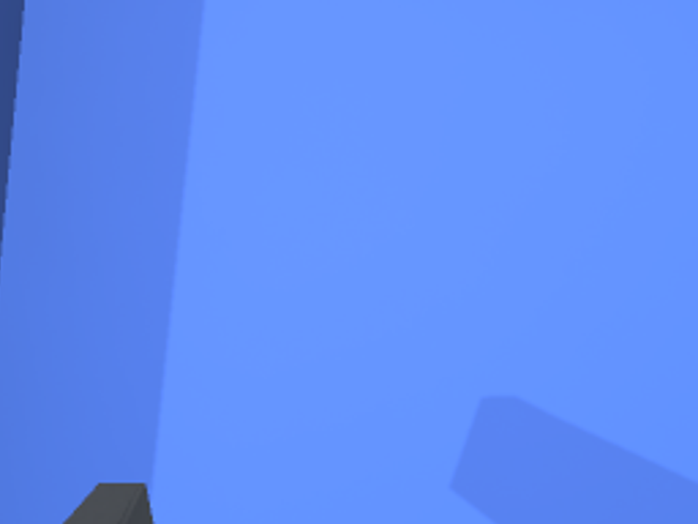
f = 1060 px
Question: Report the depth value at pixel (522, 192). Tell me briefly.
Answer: Maybe 16.5 centimetres.

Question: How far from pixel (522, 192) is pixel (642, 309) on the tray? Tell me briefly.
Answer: ~2.7 centimetres

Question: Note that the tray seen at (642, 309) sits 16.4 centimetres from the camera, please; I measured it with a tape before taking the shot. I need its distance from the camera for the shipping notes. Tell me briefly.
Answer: 16.4 centimetres, as you mentioned.

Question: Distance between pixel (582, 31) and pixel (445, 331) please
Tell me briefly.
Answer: 5.1 centimetres

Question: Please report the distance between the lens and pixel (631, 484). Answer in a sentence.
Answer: That's 16.6 centimetres.

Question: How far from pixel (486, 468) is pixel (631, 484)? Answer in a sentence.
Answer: It comes to 2.4 centimetres.

